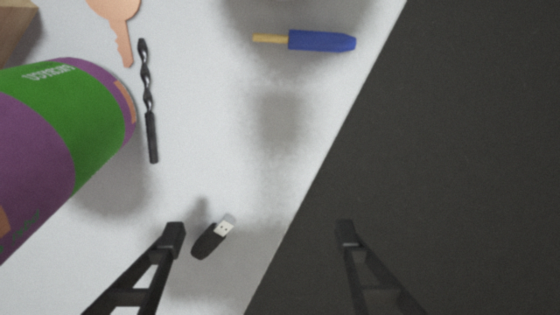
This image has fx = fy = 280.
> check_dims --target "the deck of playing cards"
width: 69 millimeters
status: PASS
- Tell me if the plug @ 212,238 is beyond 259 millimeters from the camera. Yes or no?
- no
